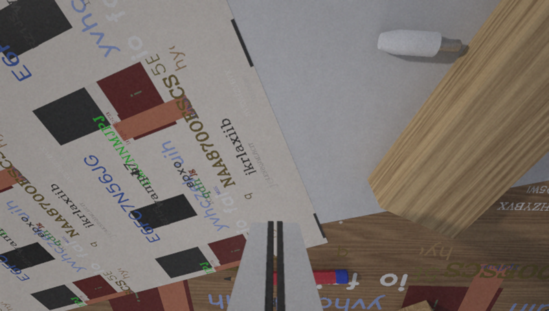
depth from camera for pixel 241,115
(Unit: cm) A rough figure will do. 15cm
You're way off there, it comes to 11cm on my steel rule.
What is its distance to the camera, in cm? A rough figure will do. 11cm
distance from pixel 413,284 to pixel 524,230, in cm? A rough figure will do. 6cm
